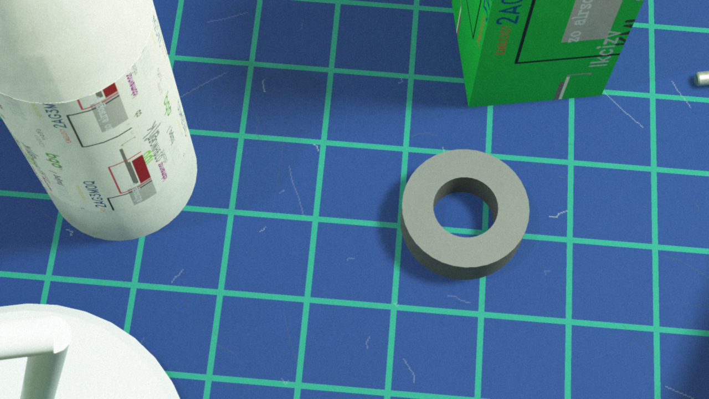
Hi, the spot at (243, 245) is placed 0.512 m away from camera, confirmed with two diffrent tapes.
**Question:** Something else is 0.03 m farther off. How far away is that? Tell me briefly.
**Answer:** It works out to 0.542 m.

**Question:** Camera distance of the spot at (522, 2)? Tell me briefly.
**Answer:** That's 0.457 m.

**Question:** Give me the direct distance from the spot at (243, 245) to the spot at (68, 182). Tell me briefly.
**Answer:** Straight line: 0.09 m.

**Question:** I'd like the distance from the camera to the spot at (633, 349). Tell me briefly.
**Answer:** 0.496 m from the camera.

